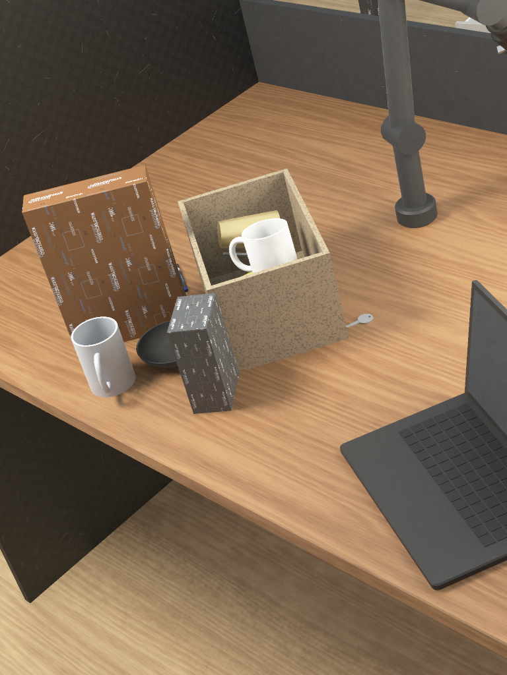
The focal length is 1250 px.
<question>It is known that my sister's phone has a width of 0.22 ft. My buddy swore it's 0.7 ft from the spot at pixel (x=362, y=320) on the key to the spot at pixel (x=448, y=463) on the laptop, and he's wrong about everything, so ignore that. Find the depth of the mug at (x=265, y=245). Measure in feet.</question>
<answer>6.4</answer>
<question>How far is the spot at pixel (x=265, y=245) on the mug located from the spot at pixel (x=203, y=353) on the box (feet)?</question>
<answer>0.7</answer>
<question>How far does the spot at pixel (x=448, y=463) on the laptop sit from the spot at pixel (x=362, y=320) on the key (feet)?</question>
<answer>1.3</answer>
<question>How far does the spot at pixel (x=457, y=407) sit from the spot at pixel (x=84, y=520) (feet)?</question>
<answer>4.3</answer>
